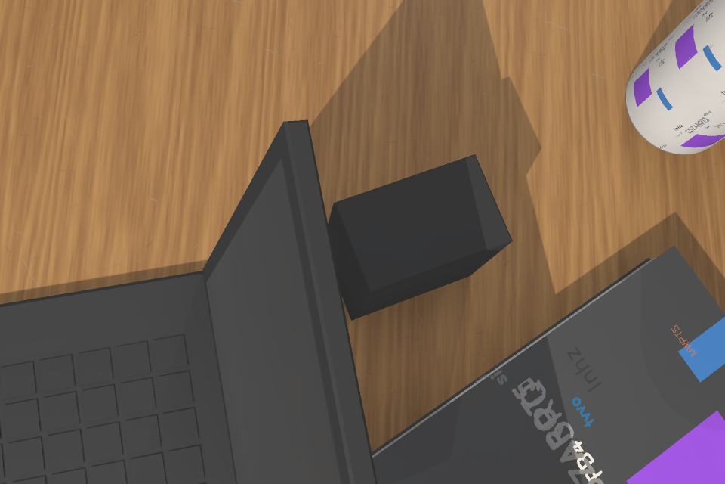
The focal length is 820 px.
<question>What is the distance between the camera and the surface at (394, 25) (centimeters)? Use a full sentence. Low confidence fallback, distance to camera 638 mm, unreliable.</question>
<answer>The surface at (394, 25) sits 49.8 centimetres from the camera.</answer>
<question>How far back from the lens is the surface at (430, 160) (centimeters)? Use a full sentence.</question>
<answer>The z-distance from the camera to the surface at (430, 160) is 48 centimetres.</answer>
